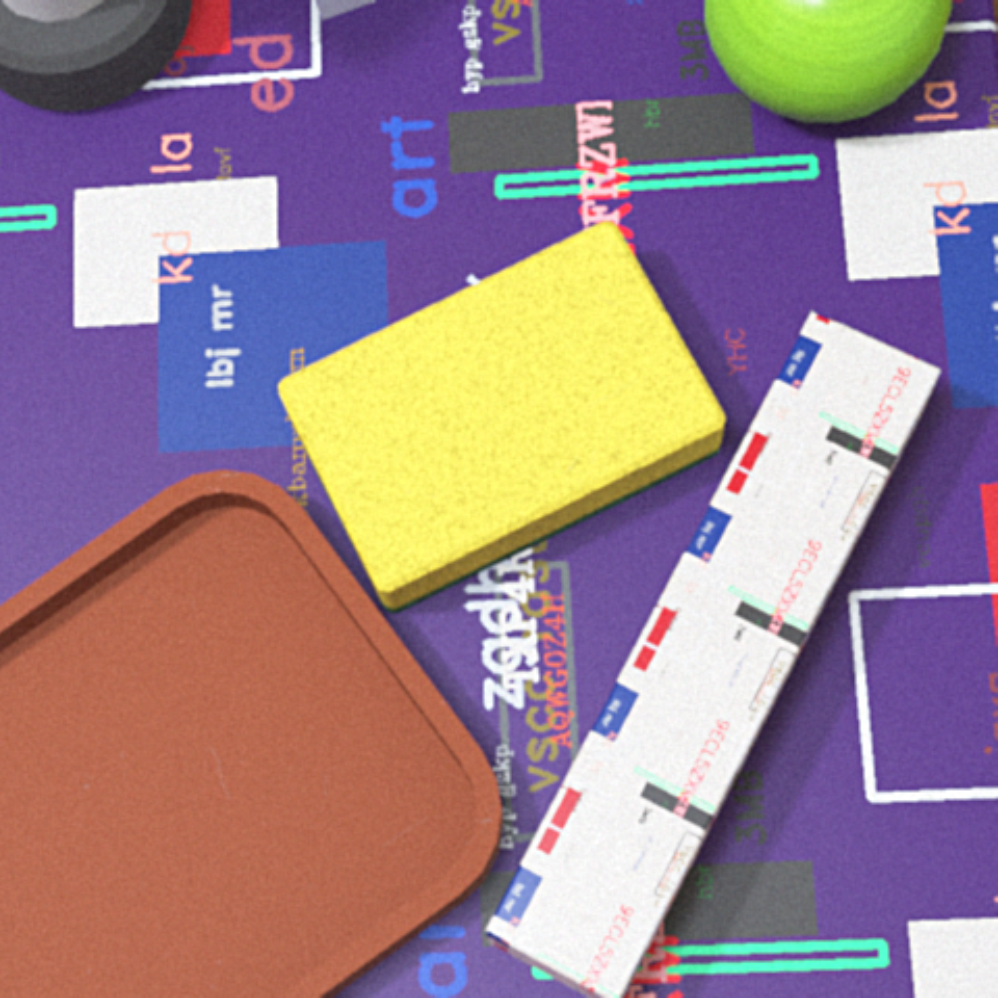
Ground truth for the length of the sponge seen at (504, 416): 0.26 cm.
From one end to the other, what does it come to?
I think there's been a mix-up: it looks like 11.2 cm, not 0.26 cm.
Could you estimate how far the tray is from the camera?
Close to 68.9 cm.
